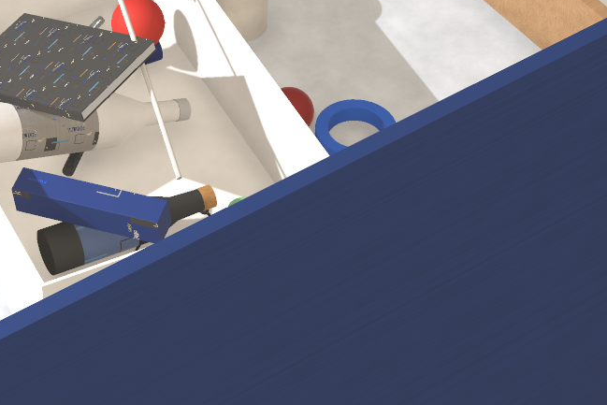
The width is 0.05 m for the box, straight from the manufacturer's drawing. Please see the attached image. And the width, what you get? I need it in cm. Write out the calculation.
Physical span = 5.0 cm (from the question)
So the width is 5.0 cm.
